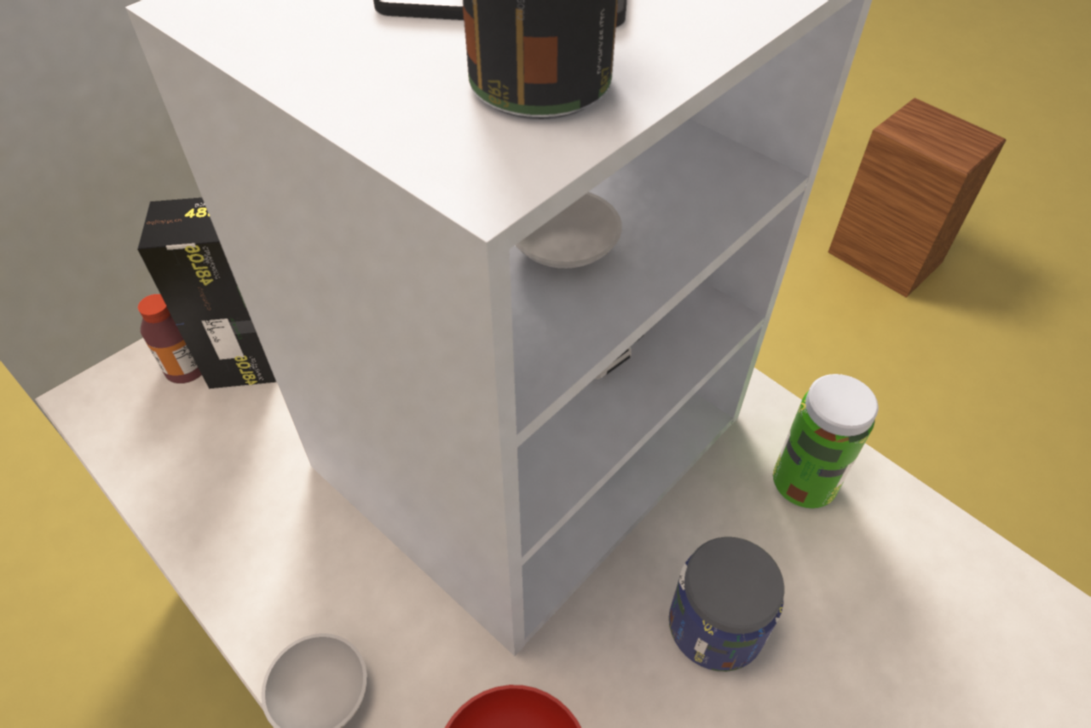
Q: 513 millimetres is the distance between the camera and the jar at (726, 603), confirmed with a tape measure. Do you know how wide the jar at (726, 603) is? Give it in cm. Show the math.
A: Depth ≈ 51.3 cm, as given
Edge pixels: (678, 580), (773, 627)
Span in the image = sqrt((773 - 678)^2 + (627 - 580)^2) = 106 px
Focal length ≈ 820 px
True span = depth * span in the image / focal length = 51.3 * 106 / 820 = 6.6 cm
